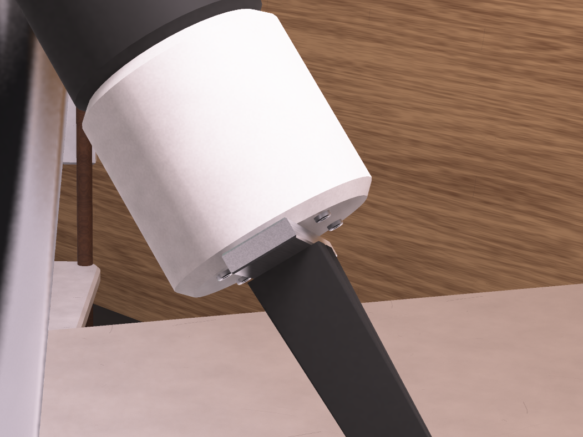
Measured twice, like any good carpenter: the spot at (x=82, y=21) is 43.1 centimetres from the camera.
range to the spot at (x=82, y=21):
43.1 centimetres.
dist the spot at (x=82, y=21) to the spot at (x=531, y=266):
263.9 centimetres.
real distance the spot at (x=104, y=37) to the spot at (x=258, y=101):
4.5 centimetres.
